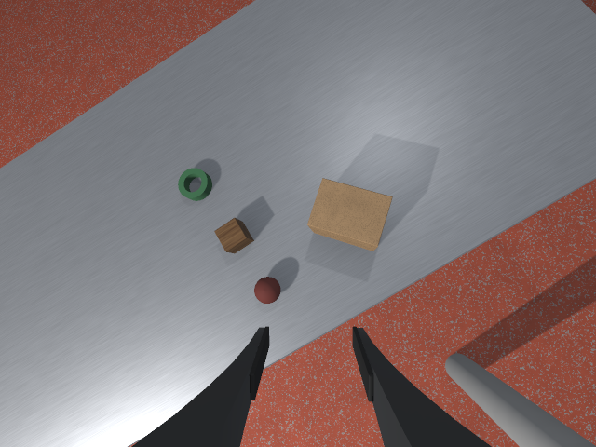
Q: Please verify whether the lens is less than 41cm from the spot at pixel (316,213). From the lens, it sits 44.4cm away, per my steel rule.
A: No
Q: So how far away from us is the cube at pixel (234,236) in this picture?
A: 50.7cm
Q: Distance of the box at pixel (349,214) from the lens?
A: 43.6cm
